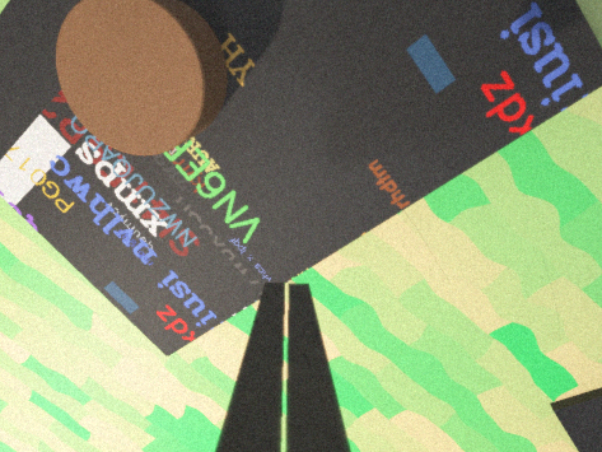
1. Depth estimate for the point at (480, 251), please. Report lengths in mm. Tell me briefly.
That's 213 millimetres.
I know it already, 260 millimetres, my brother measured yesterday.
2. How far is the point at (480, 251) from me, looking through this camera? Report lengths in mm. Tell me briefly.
It's 260 millimetres.
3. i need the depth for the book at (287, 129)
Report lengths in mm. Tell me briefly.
Depth: 217 millimetres.
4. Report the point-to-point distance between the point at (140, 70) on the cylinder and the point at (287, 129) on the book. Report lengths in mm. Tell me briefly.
I get 73 millimetres.
